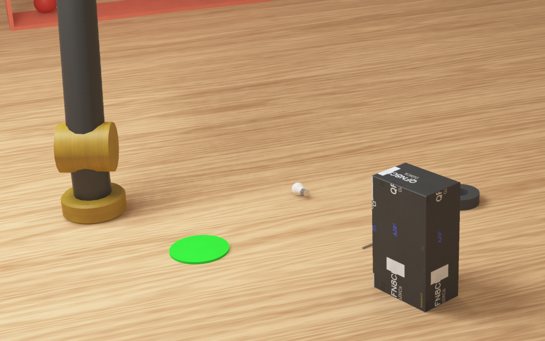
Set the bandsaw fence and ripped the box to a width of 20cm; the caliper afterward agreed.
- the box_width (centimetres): 20
